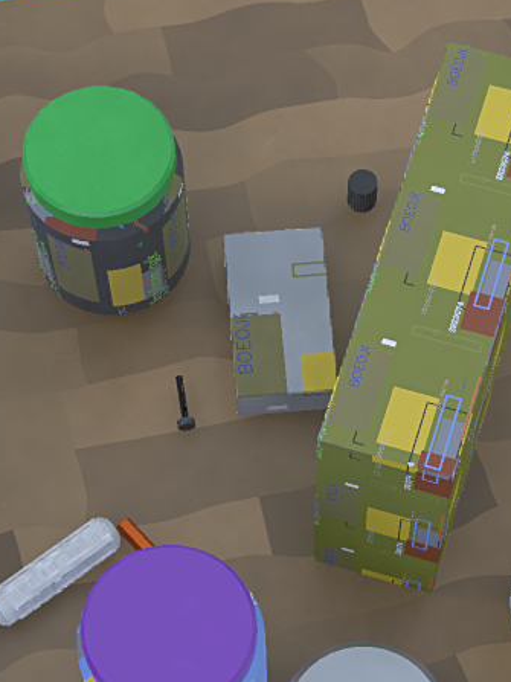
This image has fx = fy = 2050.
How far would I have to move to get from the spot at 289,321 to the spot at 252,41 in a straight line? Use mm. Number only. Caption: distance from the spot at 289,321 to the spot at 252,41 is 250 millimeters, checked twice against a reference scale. 250
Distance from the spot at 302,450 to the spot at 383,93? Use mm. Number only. 291
